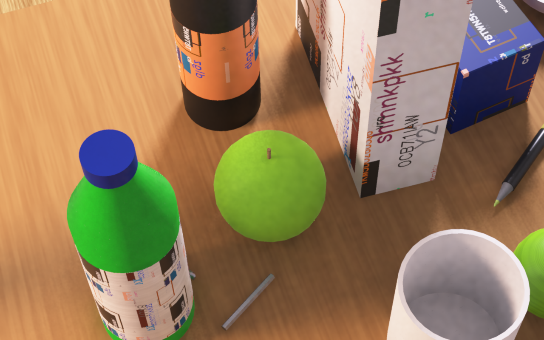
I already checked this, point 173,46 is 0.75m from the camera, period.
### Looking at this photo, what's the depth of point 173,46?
0.75m

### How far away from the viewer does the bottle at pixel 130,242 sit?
approx. 0.52m

